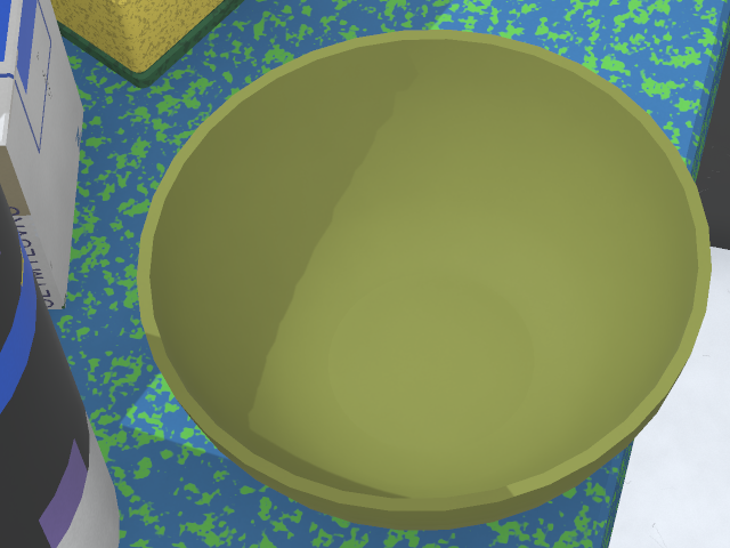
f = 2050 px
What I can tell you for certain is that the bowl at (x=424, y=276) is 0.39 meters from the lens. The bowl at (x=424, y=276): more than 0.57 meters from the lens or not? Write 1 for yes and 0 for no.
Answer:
0
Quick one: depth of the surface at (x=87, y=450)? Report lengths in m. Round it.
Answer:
The camera is 0.34 meters from the surface at (x=87, y=450).
